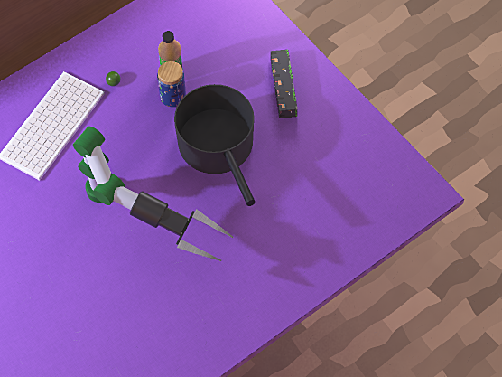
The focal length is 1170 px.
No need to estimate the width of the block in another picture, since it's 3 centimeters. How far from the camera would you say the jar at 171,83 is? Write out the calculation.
True size ≈ 6.7 cm
Endpoints: (158, 85), (184, 82)
Apparent size = √((184 − 158)² + (85 − 82)²) = 26 px
Distance from the camera = focal length × true size / apparent size = 1170 × 6.7 / 26 = 301.5 cm
